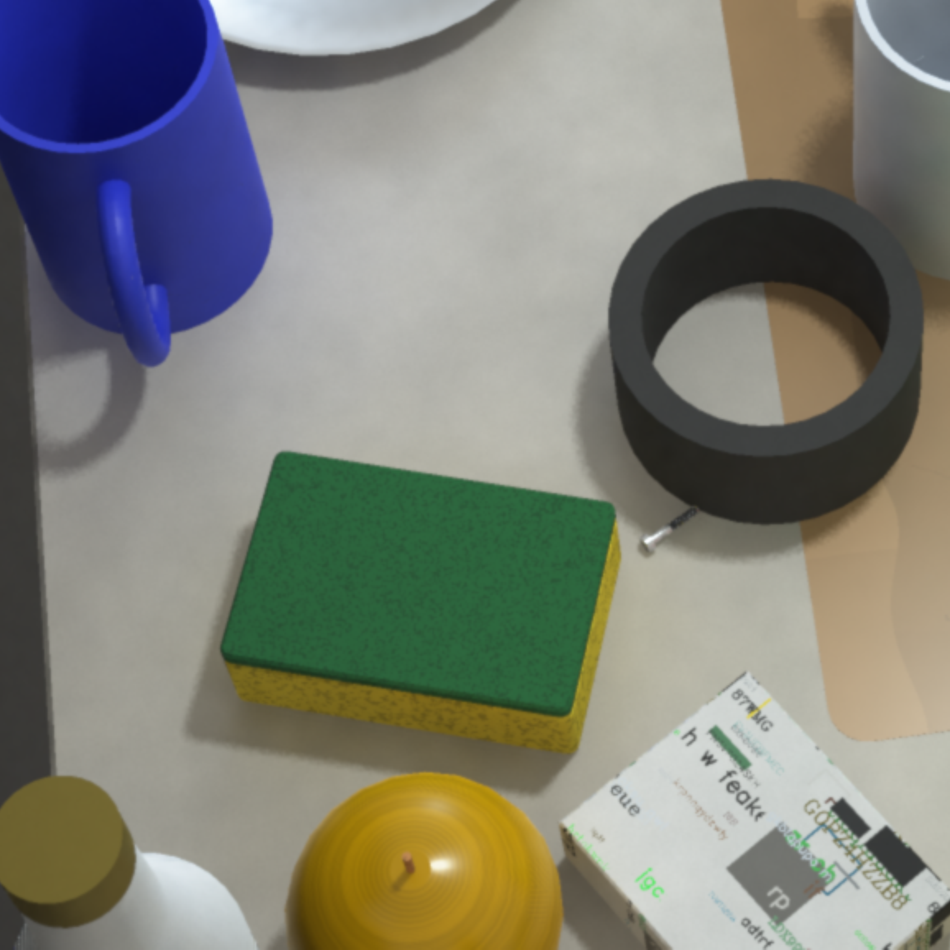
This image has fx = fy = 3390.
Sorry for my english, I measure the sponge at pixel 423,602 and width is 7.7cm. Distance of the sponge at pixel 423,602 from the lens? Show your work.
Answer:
Actual size = 7.7 cm (given)
Edges: (400, 725), (441, 475)
Size in the image = √((441 − 400)² + (725 − 475)²) = 253 px
Distance from the camera = focal length × actual size / size in the image = 3390 × 7.7 / 253 = 103.2 cm
